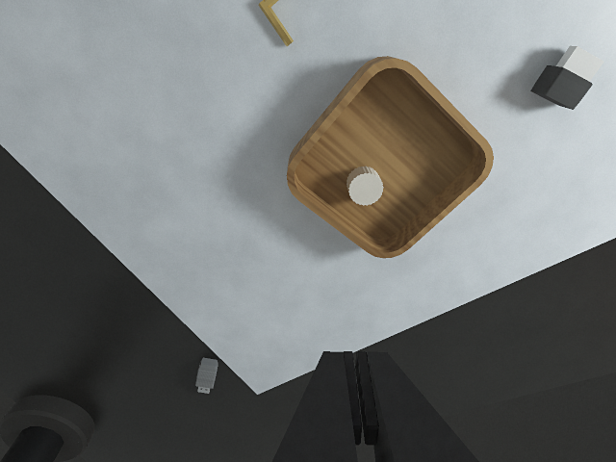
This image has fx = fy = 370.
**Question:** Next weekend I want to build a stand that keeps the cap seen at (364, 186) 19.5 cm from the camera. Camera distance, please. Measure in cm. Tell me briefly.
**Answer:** Somewhere near 26.4 centimetres.

